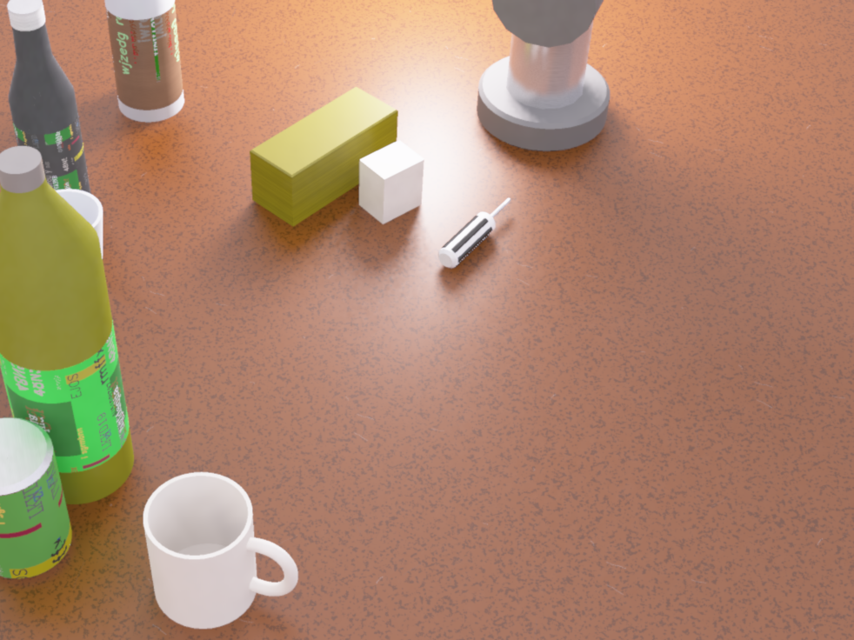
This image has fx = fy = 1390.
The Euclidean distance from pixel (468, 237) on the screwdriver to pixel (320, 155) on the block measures 0.16 metres.
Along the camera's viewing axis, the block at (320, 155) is 1.32 metres out.
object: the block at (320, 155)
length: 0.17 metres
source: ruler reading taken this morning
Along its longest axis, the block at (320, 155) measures 0.17 metres.
